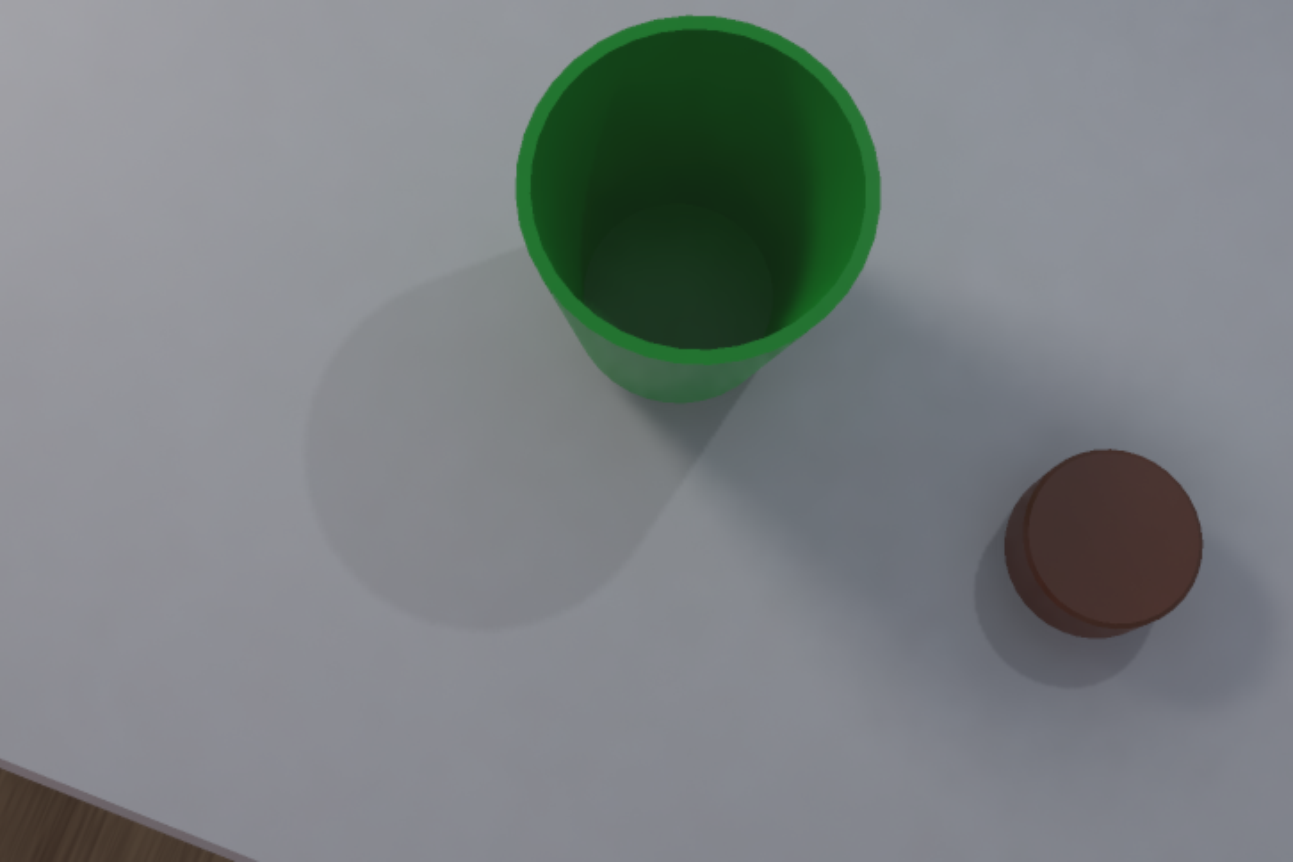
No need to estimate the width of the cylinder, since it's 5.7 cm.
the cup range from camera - 69.3 cm.
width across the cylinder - 5.7 cm.
